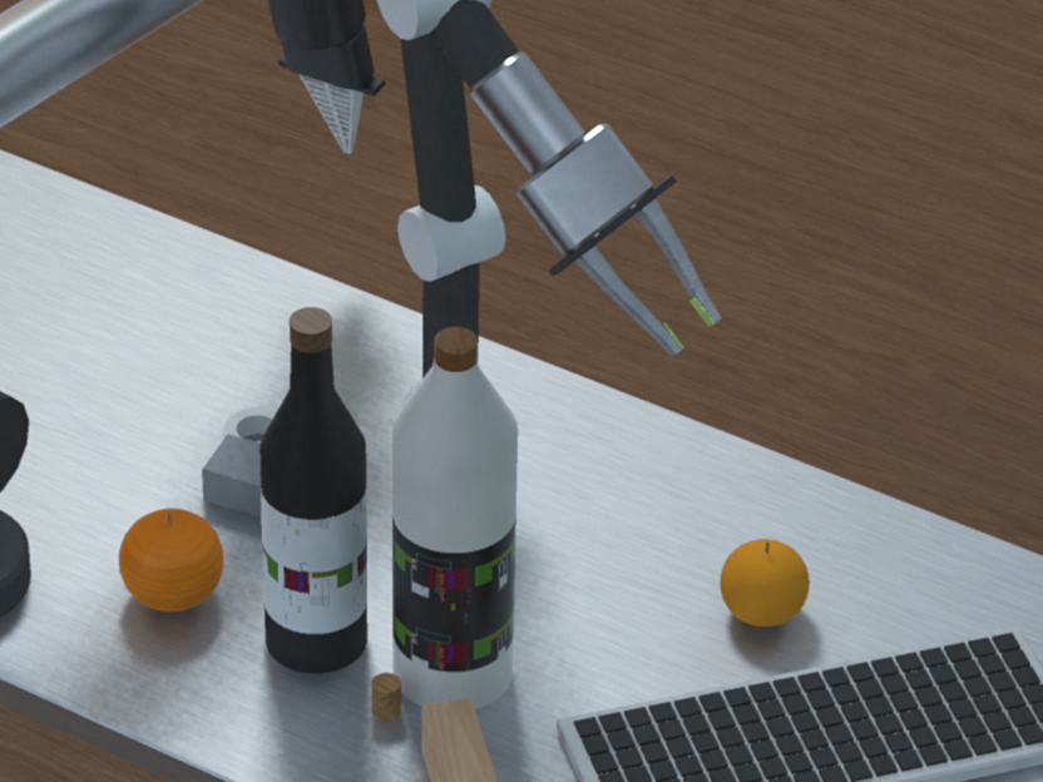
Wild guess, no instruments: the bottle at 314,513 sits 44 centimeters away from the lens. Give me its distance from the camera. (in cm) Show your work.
True span ≈ 7.5 cm
Edge pixels: (260, 491), (366, 489)
Span in pixels = √((366 - 260)² + (491 - 489)²) = 106 px
Focal length ≈ 4160 px
Depth = focal length × true span / span in pixels = 4160 × 7.5 / 106 = 294.3 cm
